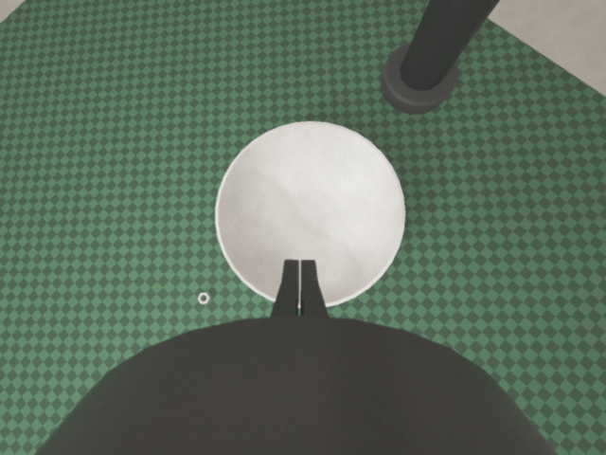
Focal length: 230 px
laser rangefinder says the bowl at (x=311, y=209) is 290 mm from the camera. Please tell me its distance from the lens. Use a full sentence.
The bowl at (x=311, y=209) has a depth from the camera of 290 mm.

